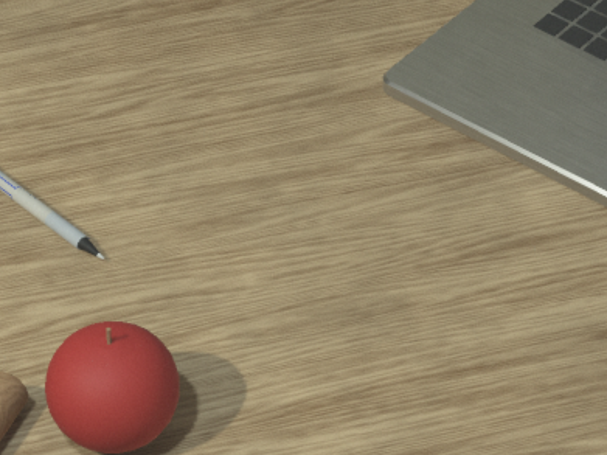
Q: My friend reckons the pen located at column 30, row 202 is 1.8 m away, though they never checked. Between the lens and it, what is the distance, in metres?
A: The pen located at column 30, row 202 is at a depth of 1.75 m.
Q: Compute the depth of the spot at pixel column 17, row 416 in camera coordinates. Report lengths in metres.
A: The depth of the spot at pixel column 17, row 416 is 1.63 m.
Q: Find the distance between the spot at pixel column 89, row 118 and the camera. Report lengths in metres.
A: Along the camera's viewing axis, the spot at pixel column 89, row 118 is 1.82 m out.
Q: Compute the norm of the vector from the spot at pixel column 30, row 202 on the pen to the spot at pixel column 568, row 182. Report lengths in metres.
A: Measured point to point, the spot at pixel column 30, row 202 on the pen and the spot at pixel column 568, row 182 are 0.32 m apart.
